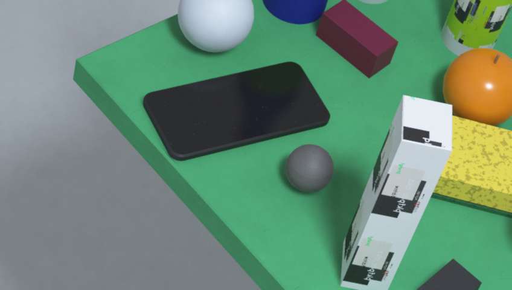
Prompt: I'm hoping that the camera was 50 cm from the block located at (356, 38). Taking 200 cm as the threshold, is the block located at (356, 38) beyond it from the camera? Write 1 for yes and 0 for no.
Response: 0

